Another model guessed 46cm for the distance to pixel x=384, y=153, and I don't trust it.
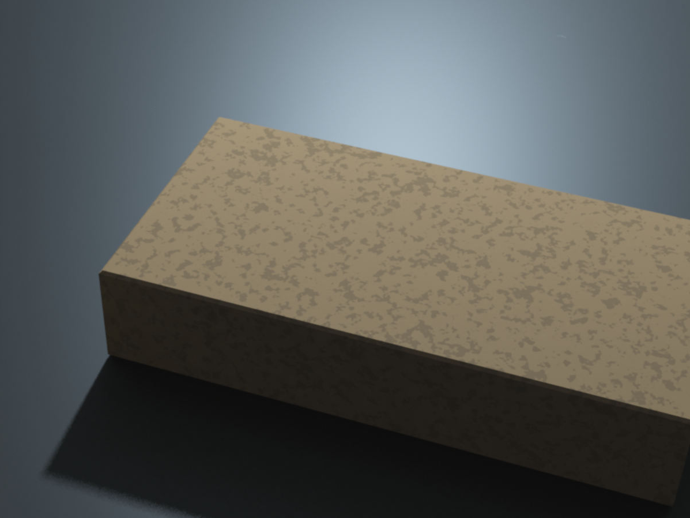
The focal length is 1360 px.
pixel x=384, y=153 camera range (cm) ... 38
